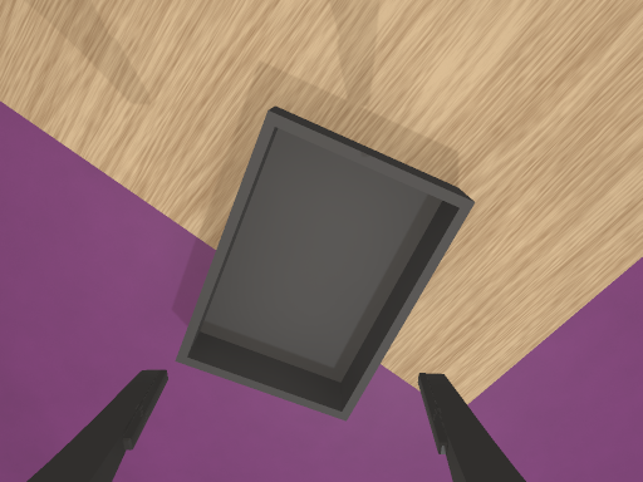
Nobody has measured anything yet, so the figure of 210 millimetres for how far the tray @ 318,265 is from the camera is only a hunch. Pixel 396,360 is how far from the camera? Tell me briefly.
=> I'd estimate 265 millimetres.
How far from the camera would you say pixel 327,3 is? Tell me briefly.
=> It's about 194 millimetres away.
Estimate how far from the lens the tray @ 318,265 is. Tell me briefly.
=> Close to 238 millimetres.
